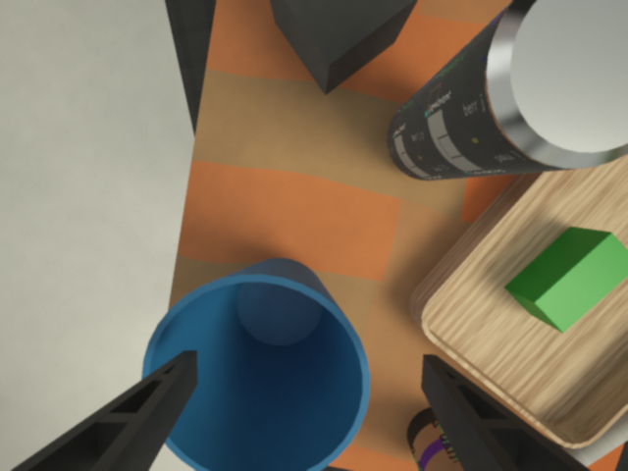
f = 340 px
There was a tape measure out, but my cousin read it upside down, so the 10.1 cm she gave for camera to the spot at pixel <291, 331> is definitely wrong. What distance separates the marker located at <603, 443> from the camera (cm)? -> The depth is 23.3 cm.
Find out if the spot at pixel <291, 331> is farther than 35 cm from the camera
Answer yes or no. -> No.
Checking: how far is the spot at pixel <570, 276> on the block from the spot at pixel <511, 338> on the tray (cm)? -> They're about 6.2 cm apart.
